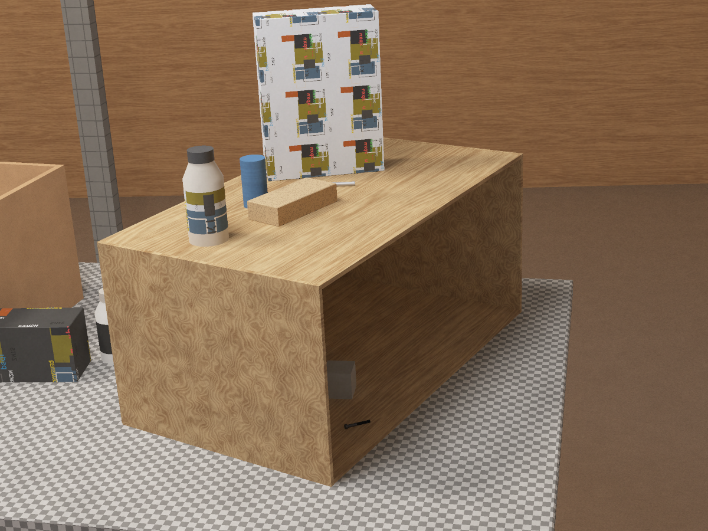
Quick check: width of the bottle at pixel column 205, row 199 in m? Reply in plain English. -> 0.05 metres or so.
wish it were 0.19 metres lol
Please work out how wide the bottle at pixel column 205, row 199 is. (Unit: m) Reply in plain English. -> Something like 0.05 metres.
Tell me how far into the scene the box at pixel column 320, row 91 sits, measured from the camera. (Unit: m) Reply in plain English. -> Its depth is about 1.49 metres.
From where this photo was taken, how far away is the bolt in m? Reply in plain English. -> About 1.37 metres from the camera.
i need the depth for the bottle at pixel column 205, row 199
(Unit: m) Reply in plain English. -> About 1.28 metres from the camera.
